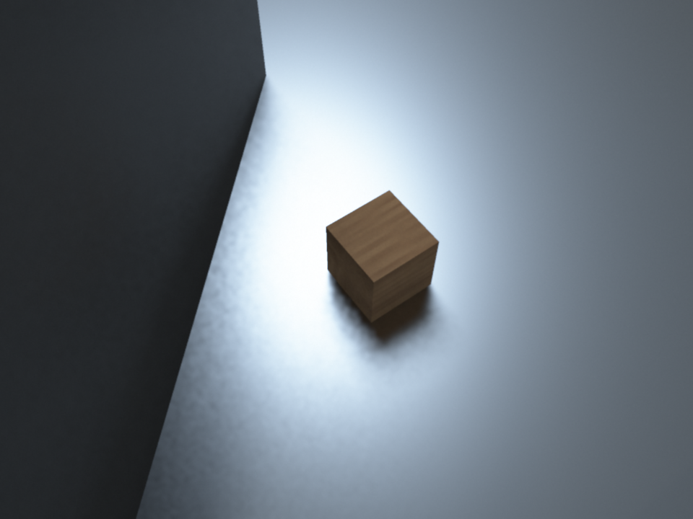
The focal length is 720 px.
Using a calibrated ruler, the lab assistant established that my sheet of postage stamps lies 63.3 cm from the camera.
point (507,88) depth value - 32.5 cm.
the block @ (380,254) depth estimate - 24.2 cm.
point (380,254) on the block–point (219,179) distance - 7.2 cm.
